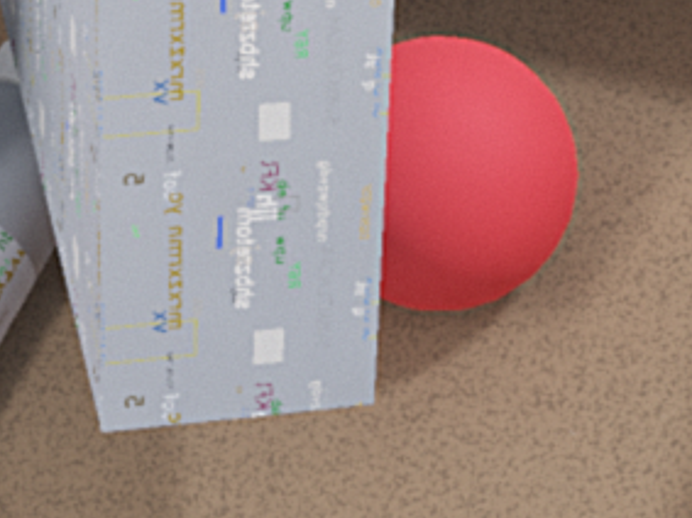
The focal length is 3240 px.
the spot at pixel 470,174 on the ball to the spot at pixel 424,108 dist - 0.019 metres
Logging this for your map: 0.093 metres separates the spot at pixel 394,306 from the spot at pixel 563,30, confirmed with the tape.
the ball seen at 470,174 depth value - 0.756 metres
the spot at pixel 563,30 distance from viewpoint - 0.849 metres
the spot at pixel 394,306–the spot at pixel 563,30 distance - 0.093 metres
